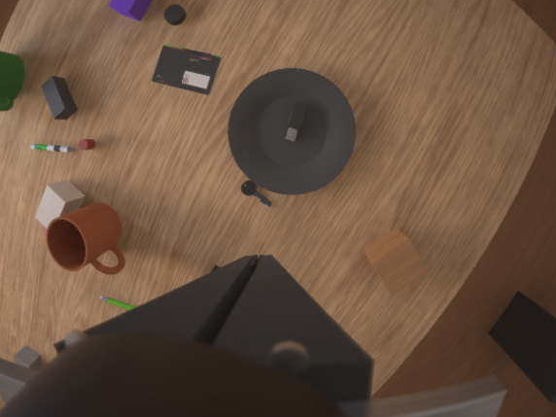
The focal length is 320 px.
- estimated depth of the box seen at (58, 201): 0.37 m
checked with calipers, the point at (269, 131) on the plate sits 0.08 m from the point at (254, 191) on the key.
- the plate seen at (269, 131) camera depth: 0.4 m
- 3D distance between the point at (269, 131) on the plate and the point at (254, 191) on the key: 0.08 m
